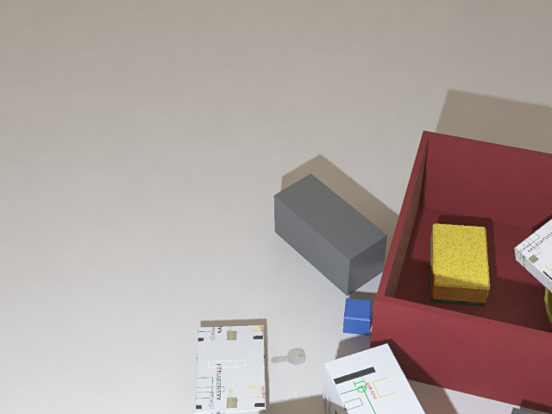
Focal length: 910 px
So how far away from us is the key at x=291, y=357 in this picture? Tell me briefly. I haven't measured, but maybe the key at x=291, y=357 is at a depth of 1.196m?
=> In camera coordinates, the key at x=291, y=357 has a depth of 0.98m.
